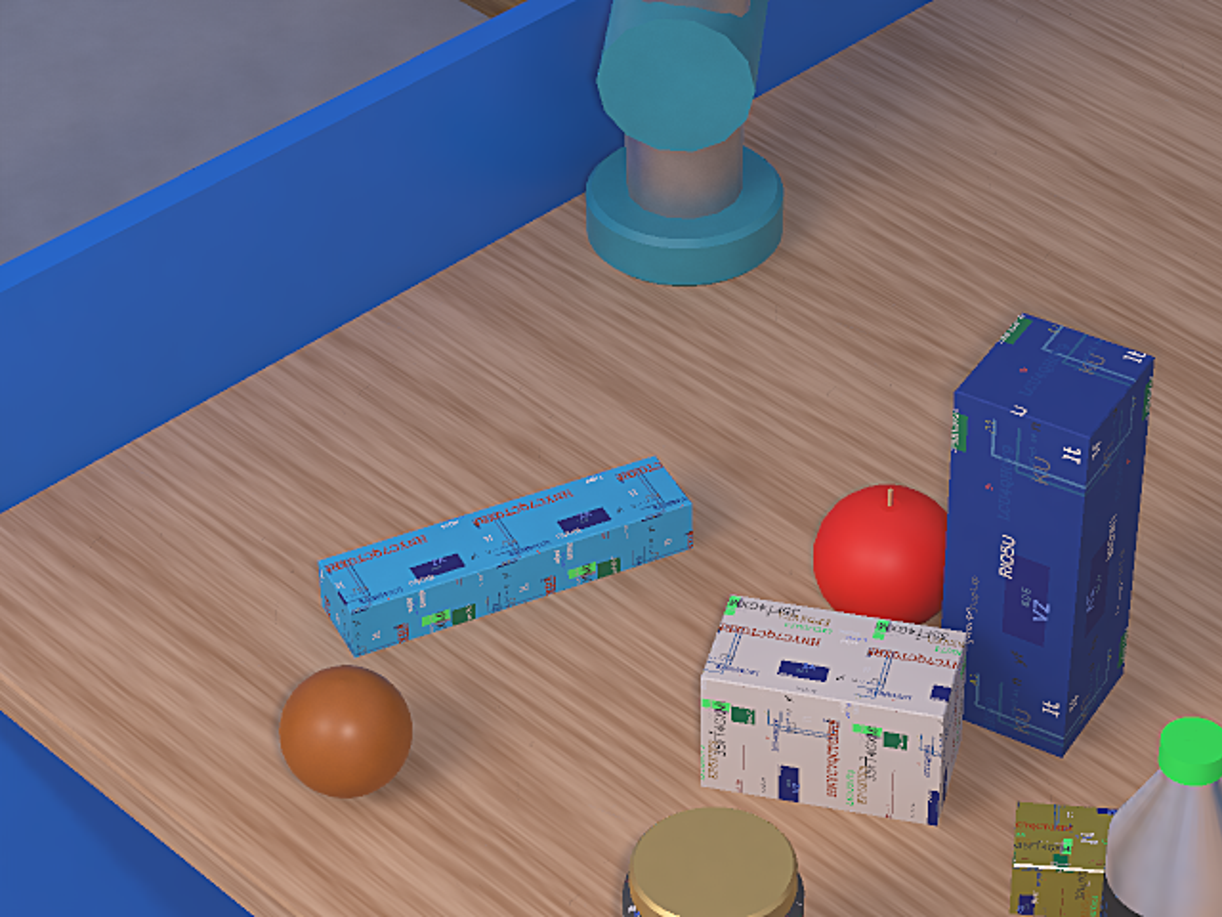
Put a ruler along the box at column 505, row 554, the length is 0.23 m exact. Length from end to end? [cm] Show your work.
True span = 23.0 cm, as given
There's nothing to calculate: the length is 23.0 cm.
